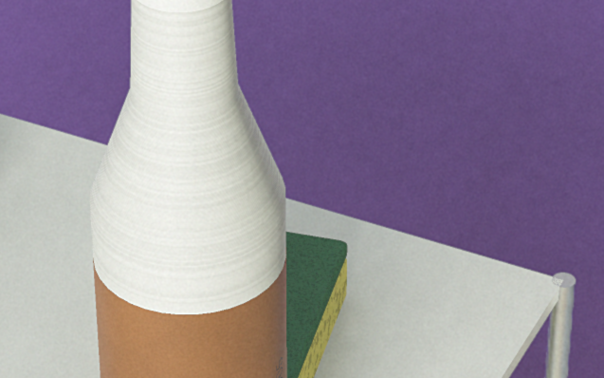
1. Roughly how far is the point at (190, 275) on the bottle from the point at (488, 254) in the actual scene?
83.4 centimetres
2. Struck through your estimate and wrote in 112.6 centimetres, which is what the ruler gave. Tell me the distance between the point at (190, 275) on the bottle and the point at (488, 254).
112.6 centimetres
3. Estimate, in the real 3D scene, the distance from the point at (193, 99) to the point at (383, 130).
105.8 centimetres
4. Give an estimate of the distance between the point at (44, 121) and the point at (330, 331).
79.9 centimetres
